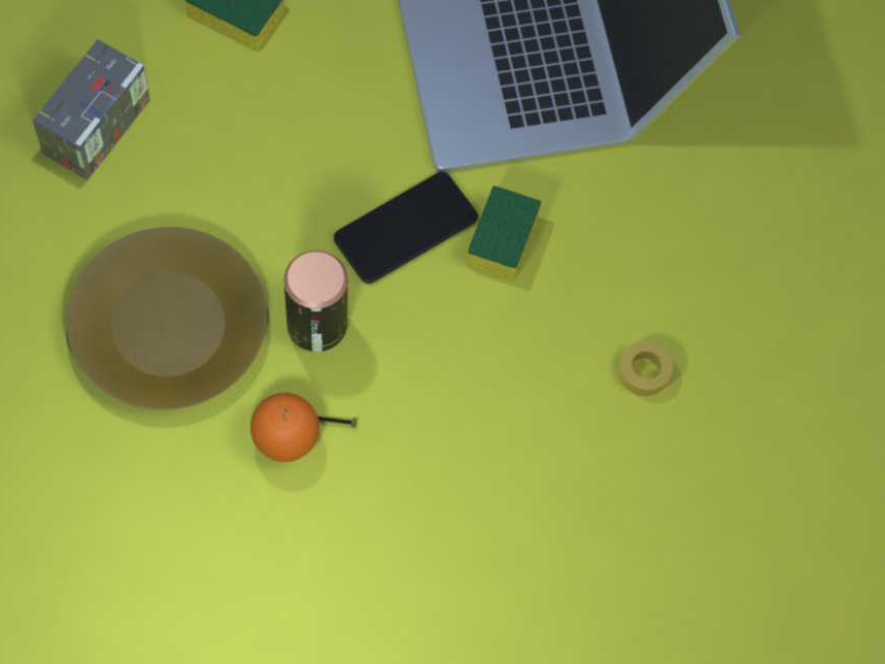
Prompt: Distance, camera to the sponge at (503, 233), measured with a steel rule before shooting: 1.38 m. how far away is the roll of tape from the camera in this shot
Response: 1.36 m

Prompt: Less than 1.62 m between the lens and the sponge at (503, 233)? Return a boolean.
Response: true

